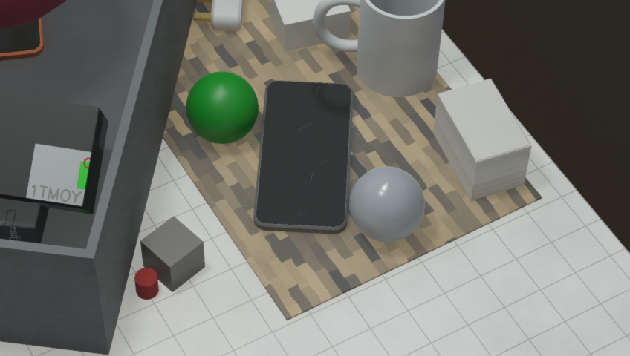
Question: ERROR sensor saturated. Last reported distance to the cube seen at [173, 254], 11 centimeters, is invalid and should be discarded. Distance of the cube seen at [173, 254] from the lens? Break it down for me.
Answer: Actual size ≈ 4.0 cm
Edge pixels: (153, 269), (196, 235)
Size in pixels = √((196 - 153)² + (269 - 235)²) = 55 px
Focal length ≈ 1630 px
Distance from the camera = focal length · actual size / size in pixels = 1630 · 4.0 / 55 = 118.5 cm
